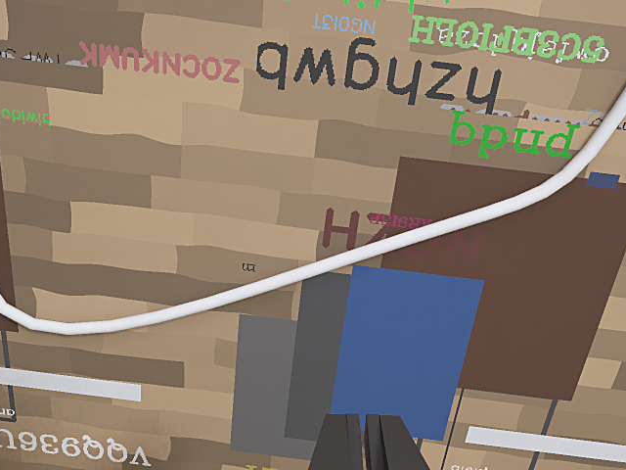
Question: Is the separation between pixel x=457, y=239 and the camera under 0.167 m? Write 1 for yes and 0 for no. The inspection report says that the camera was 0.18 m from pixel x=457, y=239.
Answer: 0

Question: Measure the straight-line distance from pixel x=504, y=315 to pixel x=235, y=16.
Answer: 0.096 m

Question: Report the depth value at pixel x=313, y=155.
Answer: 0.172 m

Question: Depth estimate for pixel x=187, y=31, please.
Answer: 0.159 m

